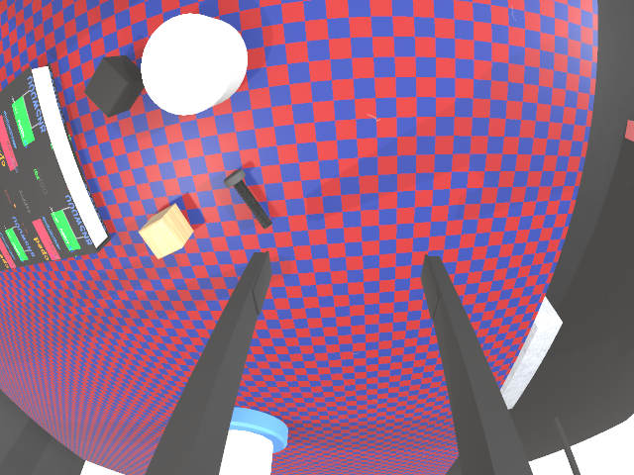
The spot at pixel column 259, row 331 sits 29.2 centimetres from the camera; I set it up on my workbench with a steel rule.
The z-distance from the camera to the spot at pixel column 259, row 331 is 29.2 centimetres.
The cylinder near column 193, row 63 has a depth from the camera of 14.8 centimetres.
